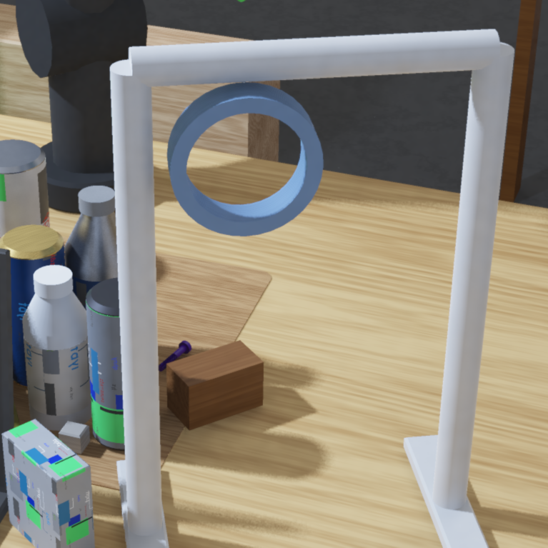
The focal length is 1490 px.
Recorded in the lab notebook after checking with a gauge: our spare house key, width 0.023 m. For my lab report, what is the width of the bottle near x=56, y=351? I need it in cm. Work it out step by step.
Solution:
Distance ≈ 118.3 cm
Endpoints: (24, 349), (88, 346)
Span in the image = √((88 - 24)² + (349 - 346)²) = 64 px
Physical span = distance · span in the image / focal length = 118.3 · 64 / 1490 = 5.1 cm
